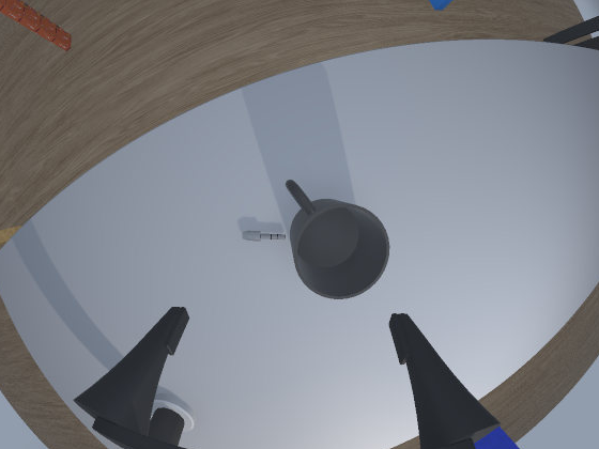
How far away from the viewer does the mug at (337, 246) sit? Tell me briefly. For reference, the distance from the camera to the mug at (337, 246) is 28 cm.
28 cm, going by the figure you gave.
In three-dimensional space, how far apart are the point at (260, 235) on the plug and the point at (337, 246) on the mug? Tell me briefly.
I get 8 cm.
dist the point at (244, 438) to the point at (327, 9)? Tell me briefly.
It comes to 147 cm.
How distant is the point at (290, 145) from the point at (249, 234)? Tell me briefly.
I get 10 cm.
